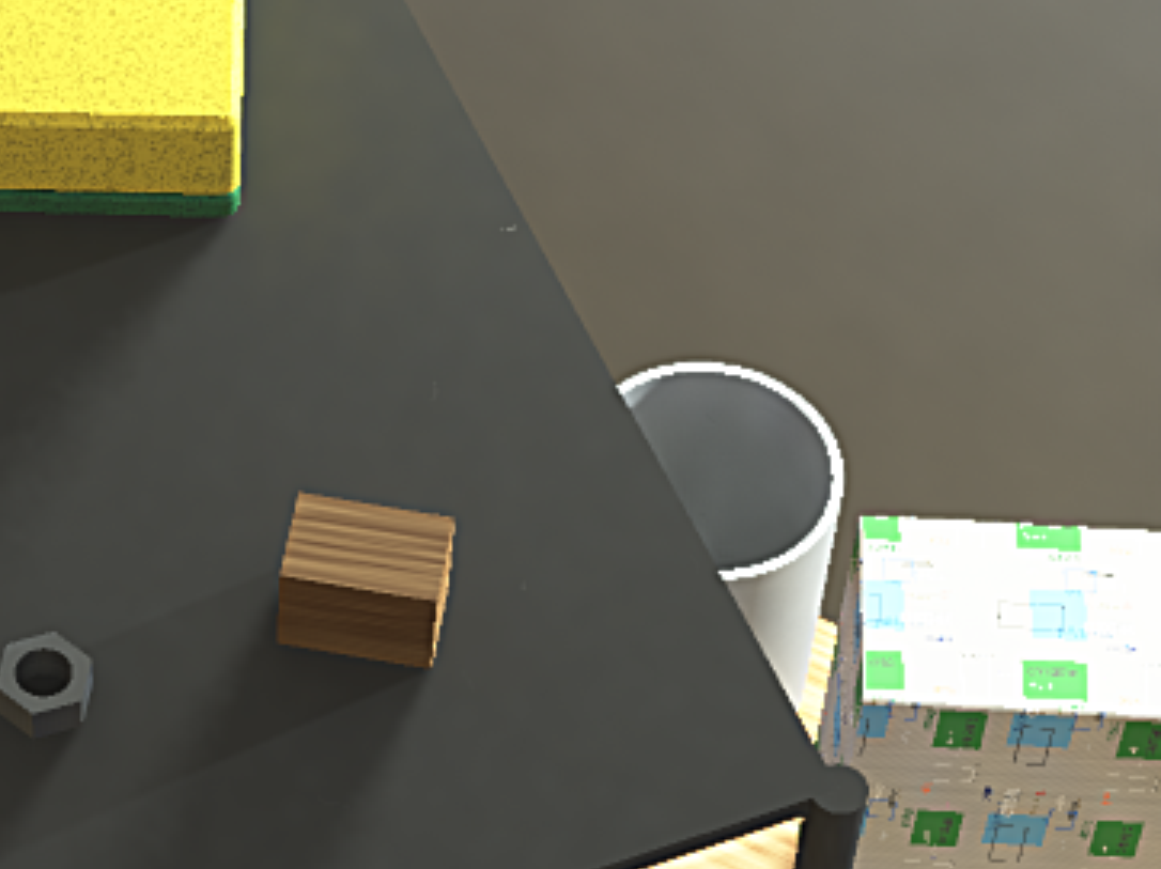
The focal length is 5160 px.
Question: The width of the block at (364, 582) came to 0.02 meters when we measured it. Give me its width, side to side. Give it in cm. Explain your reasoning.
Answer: Real span ≈ 2.0 cm, as given
No estimate is needed, so the answer is 2.0 cm.
